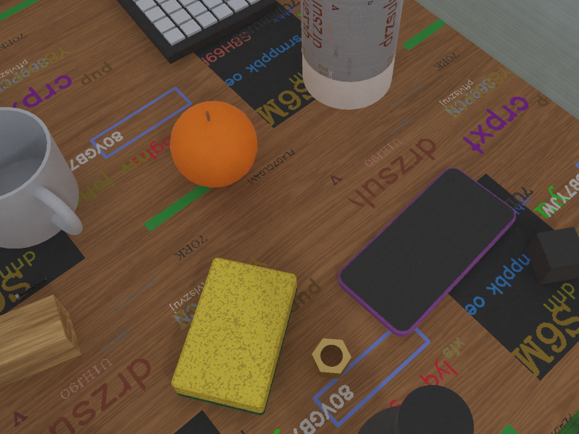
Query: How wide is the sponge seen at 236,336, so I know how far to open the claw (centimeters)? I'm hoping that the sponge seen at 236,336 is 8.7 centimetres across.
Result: About 7 centimetres
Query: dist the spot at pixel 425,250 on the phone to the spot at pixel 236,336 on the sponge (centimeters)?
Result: About 17 centimetres
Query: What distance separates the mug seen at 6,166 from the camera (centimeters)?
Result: About 61.1 centimetres
